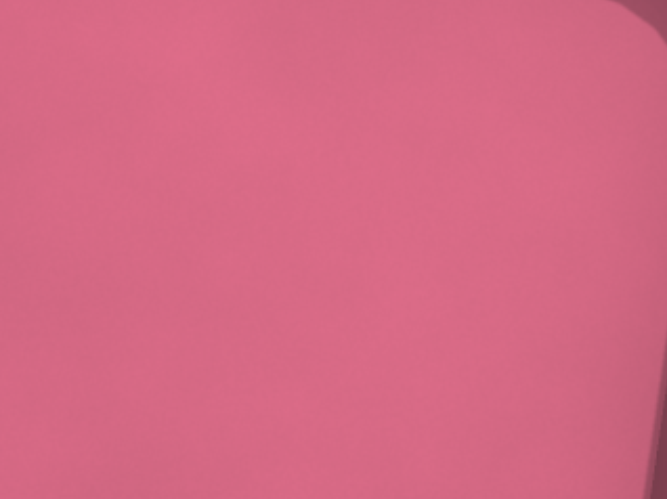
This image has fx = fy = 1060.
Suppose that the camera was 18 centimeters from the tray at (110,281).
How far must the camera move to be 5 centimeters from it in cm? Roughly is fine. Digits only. 13
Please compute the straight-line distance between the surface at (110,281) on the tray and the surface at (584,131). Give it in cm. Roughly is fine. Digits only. 9
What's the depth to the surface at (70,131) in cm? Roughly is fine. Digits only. 18
